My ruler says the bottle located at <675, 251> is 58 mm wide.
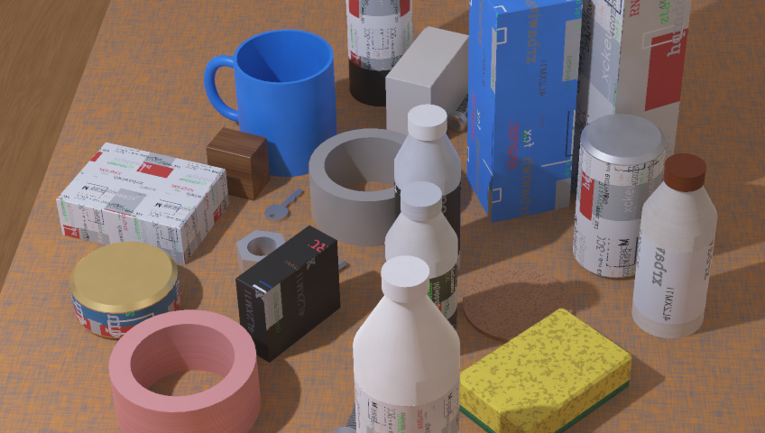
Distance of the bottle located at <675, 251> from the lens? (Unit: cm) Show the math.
Actual size = 5.8 cm (your figure)
Opposite edges: (638, 241), (713, 249)
Apparent size = sqrt((713 - 638)^2 + (249 - 241)^2) = 75 px
Focal length ≈ 1610 px
Depth = focal length * actual size / apparent size = 1610 * 5.8 / 75 = 124.5 cm
